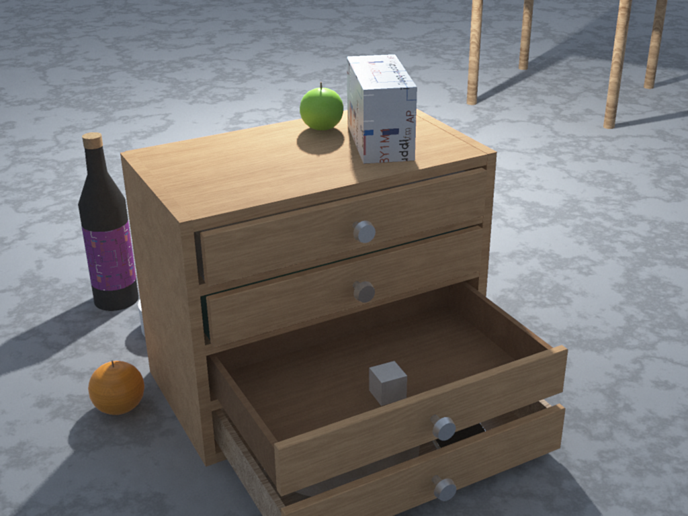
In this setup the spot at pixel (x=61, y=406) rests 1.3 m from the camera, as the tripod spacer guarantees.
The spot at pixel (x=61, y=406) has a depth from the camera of 1.3 m.
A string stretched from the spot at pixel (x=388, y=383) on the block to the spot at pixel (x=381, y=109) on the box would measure 0.342 m.
